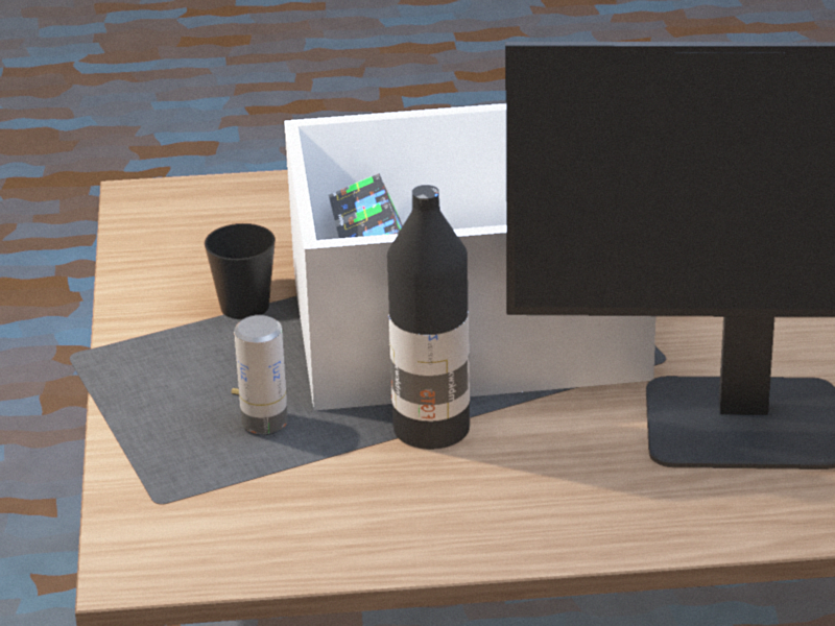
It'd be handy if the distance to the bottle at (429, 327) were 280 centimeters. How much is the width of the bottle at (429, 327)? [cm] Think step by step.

Depth ≈ 258.9 cm
Edge pixels: (389, 318), (467, 316)
Span in the image = √((467 - 389)² + (318 - 316)²) = 78 px
Focal length ≈ 2360 px
True span = depth · span in the image / focal length = 258.9 · 78 / 2360 = 8.6 cm
